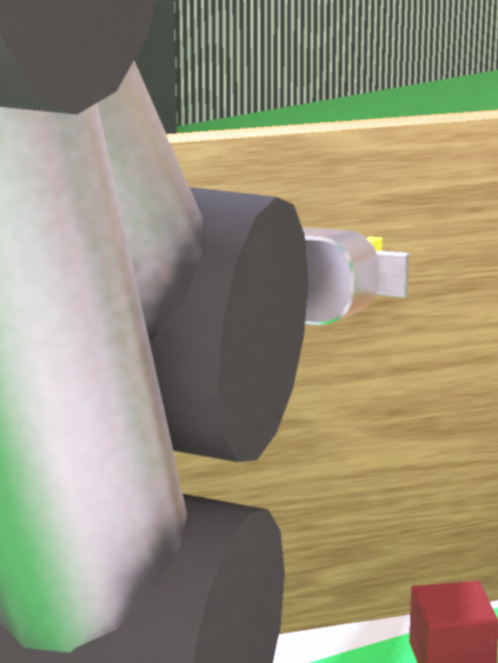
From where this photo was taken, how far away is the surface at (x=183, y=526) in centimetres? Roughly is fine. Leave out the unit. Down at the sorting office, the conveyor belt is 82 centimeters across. 50
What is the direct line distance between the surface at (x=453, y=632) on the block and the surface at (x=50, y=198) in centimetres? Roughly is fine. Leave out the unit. 40
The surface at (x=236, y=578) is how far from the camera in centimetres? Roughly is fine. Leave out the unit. 50
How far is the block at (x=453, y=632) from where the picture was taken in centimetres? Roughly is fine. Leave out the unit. 71
